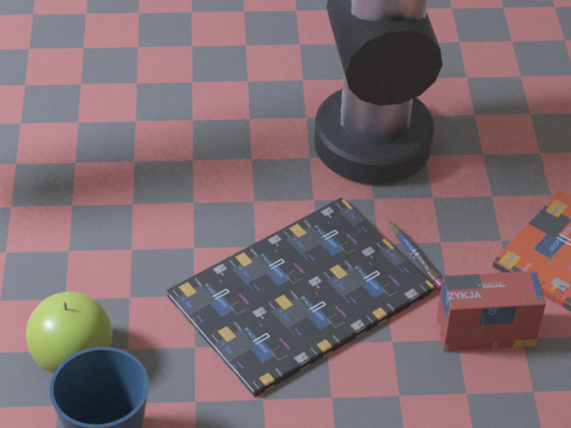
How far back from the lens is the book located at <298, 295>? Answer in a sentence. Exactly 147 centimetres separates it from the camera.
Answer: The z-distance from the camera to the book located at <298, 295> is 147 centimetres.
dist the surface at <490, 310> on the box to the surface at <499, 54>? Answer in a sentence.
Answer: The surface at <490, 310> on the box and the surface at <499, 54> are 48 centimetres apart.
